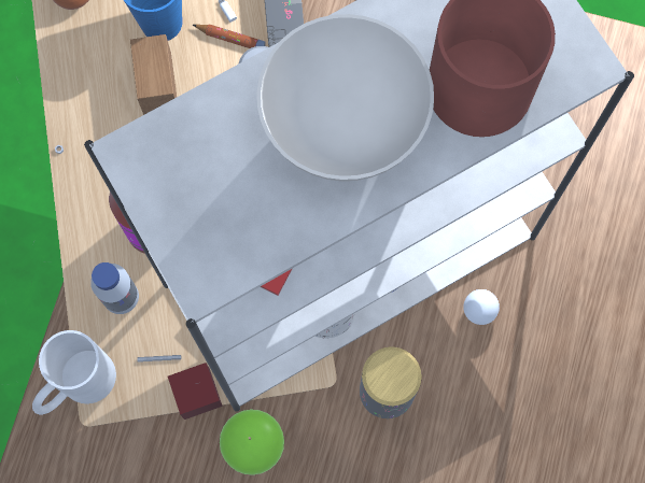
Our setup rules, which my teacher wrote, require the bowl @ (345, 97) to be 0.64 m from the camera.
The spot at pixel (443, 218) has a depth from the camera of 1.172 m.
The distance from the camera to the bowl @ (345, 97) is 1.023 m.
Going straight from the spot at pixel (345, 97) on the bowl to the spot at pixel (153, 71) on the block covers 0.555 m.
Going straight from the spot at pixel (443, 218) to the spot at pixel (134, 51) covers 0.544 m.
